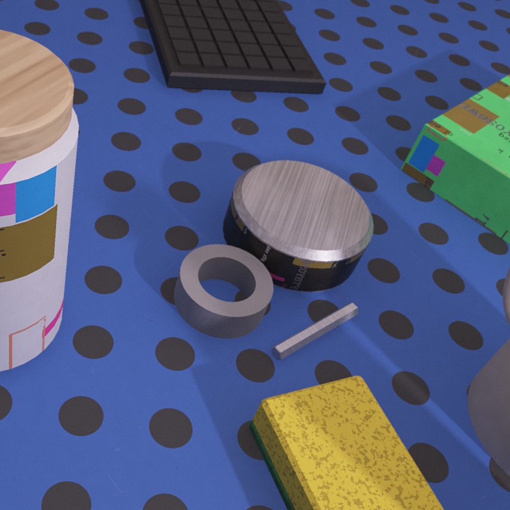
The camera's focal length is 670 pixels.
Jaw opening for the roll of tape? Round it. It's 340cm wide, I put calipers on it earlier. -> 340cm can't be right. It looks like about 5cm.
